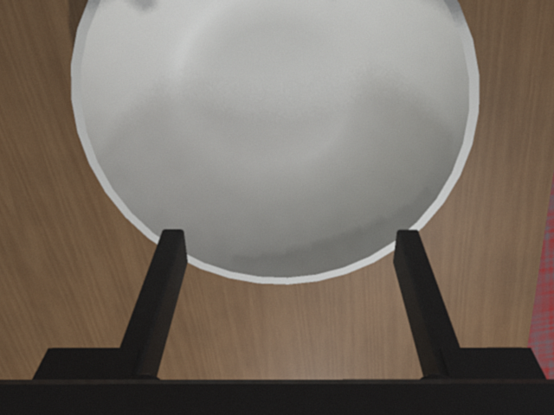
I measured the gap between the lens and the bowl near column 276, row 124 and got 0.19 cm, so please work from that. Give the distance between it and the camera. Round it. It looks closer to 0.19 m, so I'd double-check that 0.19 cm.
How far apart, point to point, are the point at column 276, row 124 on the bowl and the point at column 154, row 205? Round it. approximately 0.05 m
